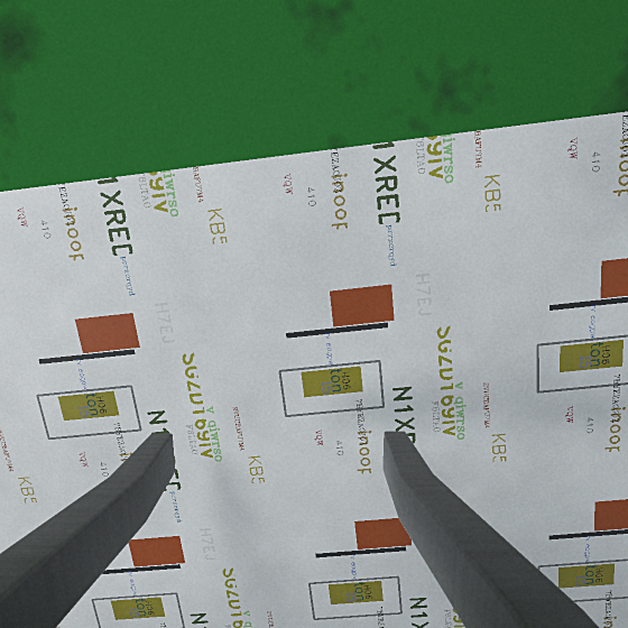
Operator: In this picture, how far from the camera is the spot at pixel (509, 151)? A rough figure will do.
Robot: 13 cm.
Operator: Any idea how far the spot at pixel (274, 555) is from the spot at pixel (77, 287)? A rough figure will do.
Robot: 13 cm.
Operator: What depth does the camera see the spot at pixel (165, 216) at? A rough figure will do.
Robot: 14 cm.
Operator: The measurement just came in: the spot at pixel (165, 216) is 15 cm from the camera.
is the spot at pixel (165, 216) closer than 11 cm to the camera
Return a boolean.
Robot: False
